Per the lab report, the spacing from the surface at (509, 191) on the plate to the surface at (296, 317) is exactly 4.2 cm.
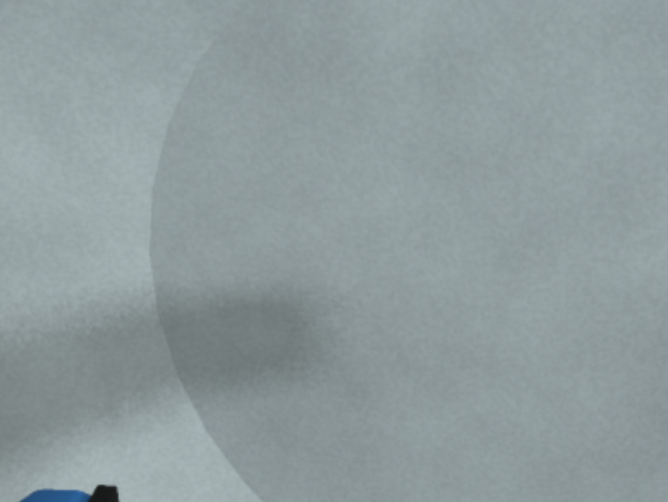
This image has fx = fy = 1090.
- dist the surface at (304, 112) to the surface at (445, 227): 2.6 cm
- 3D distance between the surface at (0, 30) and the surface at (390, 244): 6.2 cm
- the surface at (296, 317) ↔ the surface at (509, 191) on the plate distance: 4.2 cm
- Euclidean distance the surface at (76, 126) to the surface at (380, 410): 6.5 cm
